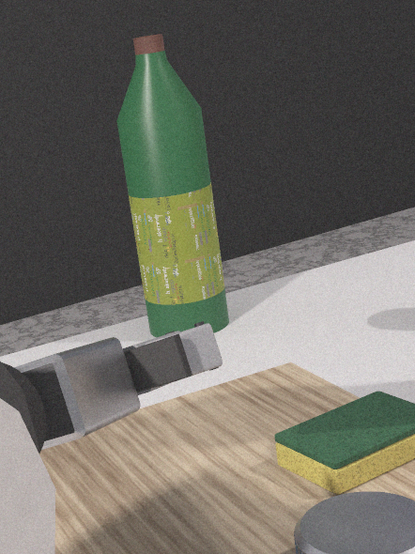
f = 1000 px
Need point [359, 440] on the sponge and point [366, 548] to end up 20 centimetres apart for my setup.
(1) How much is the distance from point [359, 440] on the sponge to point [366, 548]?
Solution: Roughly 15.6 centimetres in a straight line.
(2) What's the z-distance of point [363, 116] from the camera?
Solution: Roughly 407.8 centimetres.
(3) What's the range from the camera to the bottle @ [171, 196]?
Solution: Around 101.4 centimetres.
